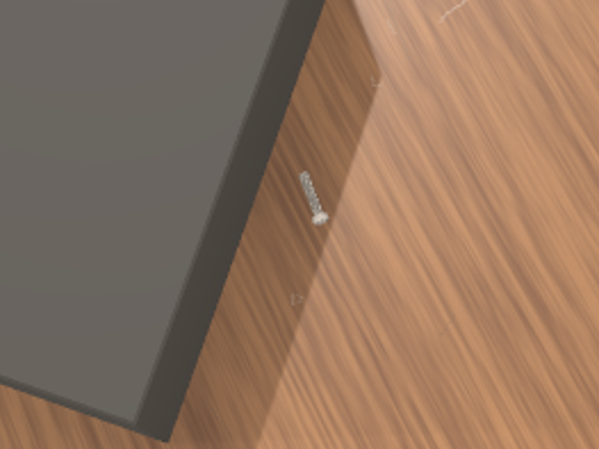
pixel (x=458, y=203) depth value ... 0.357 meters
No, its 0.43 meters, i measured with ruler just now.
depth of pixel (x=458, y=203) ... 0.43 meters
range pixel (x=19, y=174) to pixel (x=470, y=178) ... 0.161 meters
